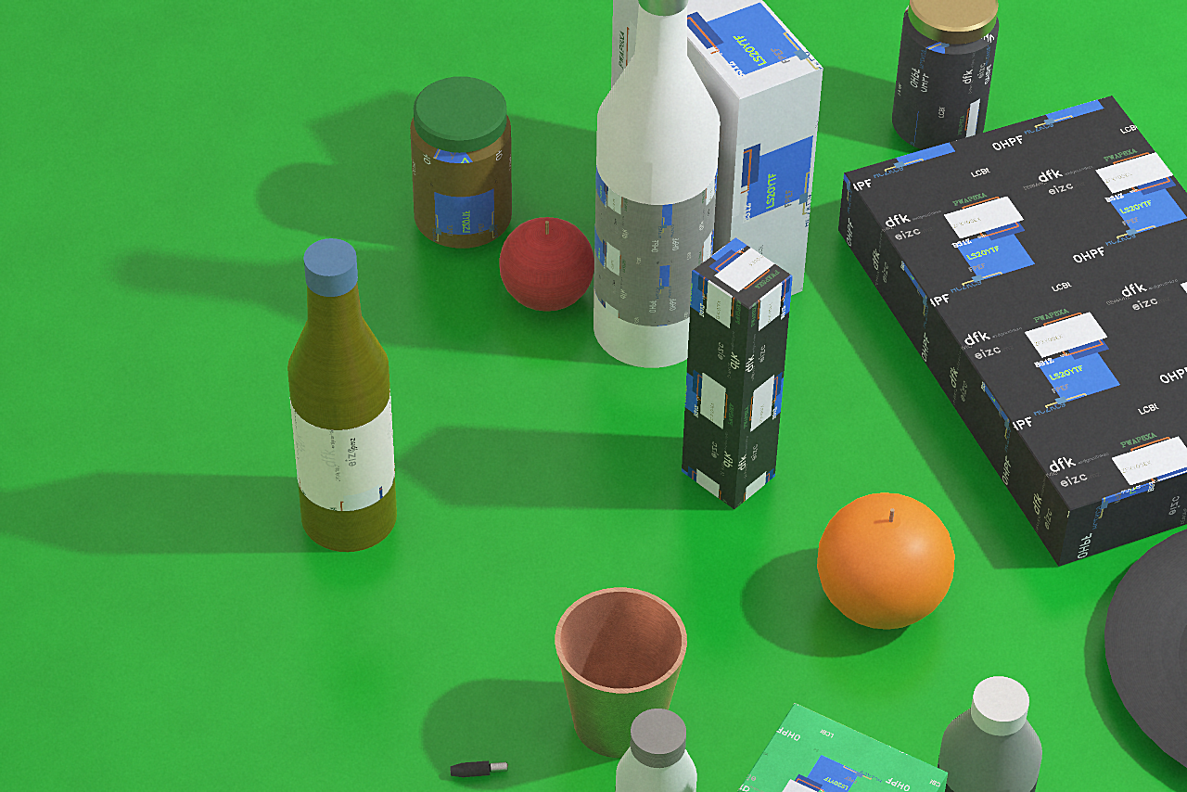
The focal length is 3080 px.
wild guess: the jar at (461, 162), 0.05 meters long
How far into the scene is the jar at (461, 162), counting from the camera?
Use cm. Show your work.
Real span ≈ 11.7 cm
Opposite edges: (459, 76), (463, 247)
Span in the image = sqrt((463 - 459)^2 + (247 - 76)^2) = 171 px
Depth = focal length * real span / span in the image = 3080 * 11.7 / 171 = 210.7 cm
